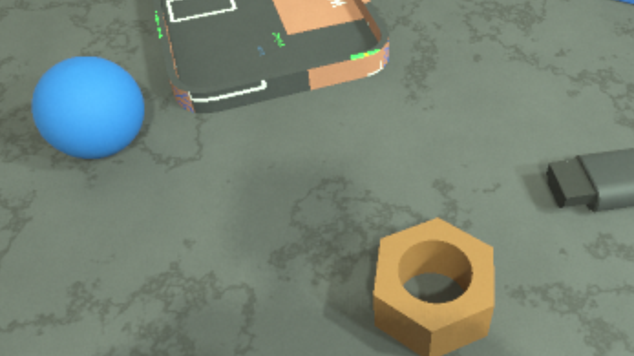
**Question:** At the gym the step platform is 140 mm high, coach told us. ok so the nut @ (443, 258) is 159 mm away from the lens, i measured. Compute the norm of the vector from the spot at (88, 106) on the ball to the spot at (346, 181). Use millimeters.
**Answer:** About 75 millimetres

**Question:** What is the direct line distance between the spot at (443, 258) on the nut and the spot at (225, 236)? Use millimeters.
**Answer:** About 61 millimetres

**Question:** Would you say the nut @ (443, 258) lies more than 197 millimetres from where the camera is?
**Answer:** Nope

